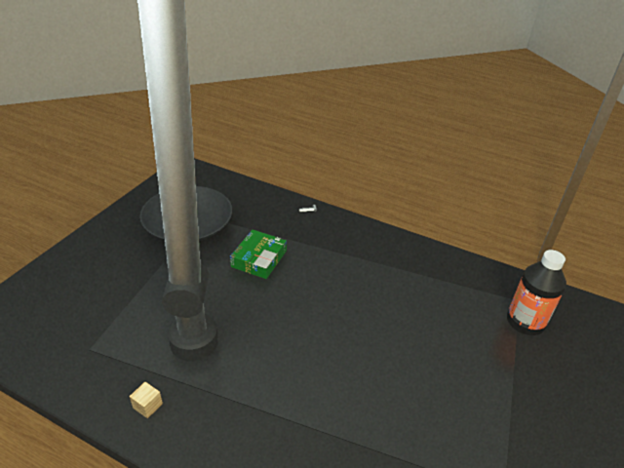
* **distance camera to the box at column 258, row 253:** 94.8 cm
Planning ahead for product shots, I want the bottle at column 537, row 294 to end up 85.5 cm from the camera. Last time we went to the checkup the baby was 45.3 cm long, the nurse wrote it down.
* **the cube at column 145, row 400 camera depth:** 71.7 cm
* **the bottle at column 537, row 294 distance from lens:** 81.4 cm
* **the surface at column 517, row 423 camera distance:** 74.5 cm
